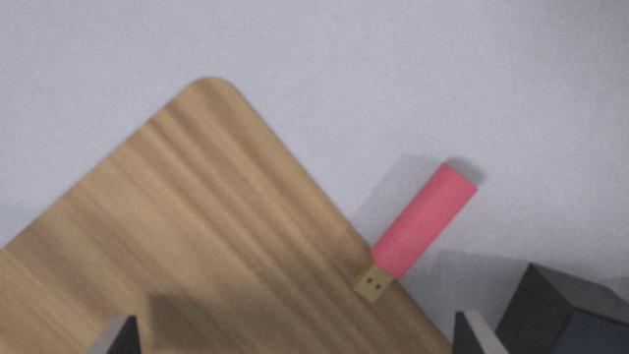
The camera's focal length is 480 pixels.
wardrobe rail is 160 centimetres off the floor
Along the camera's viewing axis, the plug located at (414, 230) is 14.2 centimetres out.
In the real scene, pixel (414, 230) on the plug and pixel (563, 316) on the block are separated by 4.7 centimetres, point to point.
